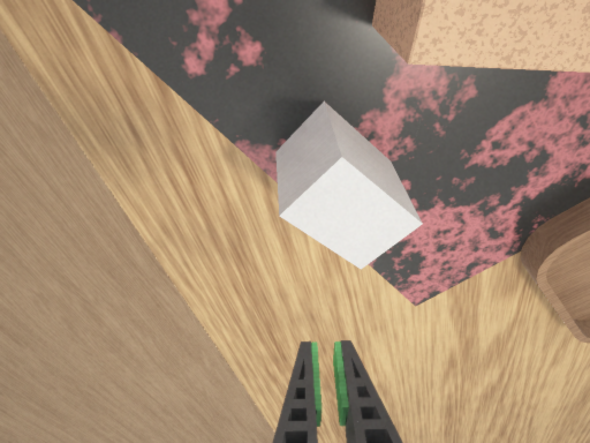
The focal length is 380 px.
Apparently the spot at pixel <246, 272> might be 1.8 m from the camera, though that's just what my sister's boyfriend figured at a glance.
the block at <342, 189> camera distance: 0.193 m
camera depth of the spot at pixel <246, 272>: 0.326 m
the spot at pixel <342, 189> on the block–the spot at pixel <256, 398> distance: 0.367 m
